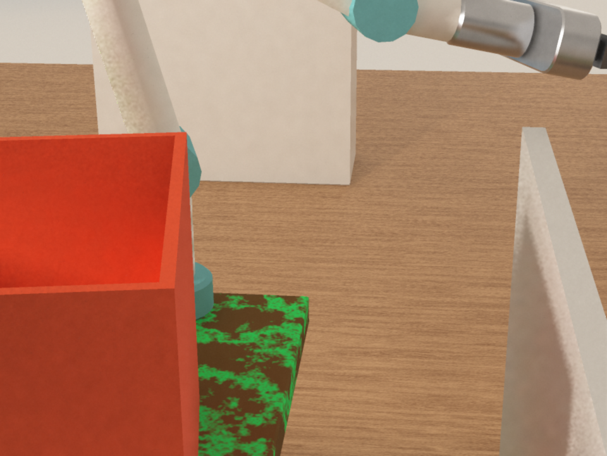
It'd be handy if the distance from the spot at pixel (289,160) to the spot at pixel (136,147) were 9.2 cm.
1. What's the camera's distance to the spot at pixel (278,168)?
approx. 366.9 cm
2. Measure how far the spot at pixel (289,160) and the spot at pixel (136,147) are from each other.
approx. 286.5 cm
